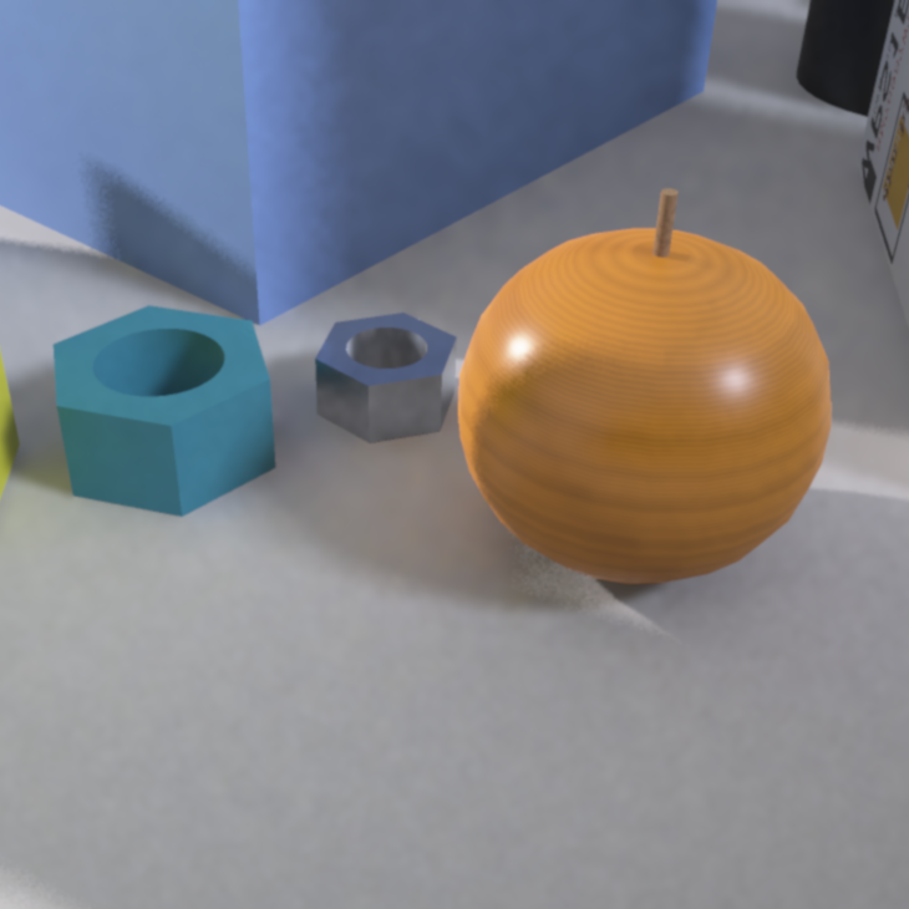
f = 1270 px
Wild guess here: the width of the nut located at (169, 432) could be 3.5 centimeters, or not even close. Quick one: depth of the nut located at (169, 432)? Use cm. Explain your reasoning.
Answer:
Physical size ≈ 3.8 cm
Edge pixels: (58, 417), (271, 404)
Apparent size = √((271 − 58)² + (417 − 404)²) = 213 px
Depth = focal length × physical size ÷ apparent size = 1270 × 3.8 ÷ 213 = 22.7 cm
